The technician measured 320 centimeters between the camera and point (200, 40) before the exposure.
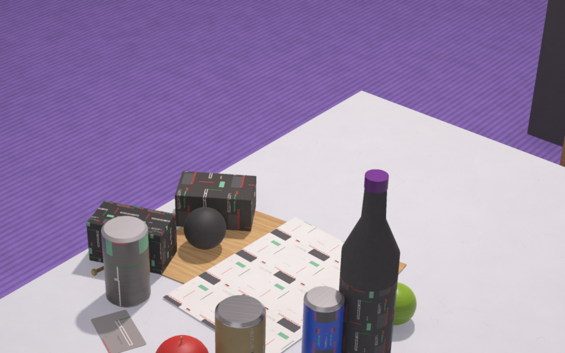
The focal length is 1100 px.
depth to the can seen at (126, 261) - 121 centimeters
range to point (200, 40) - 320 centimeters
